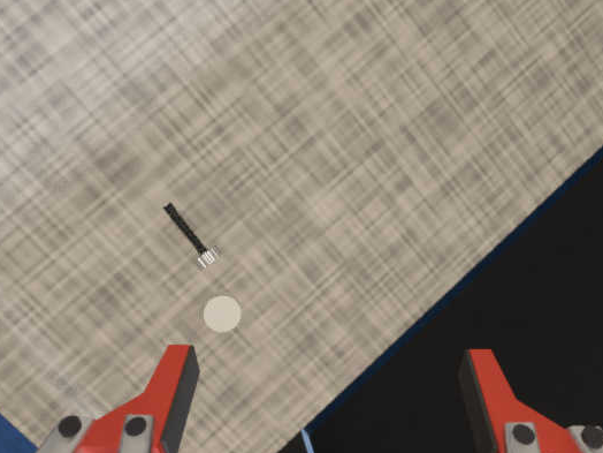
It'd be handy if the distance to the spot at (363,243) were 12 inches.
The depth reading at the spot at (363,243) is 14 inches.
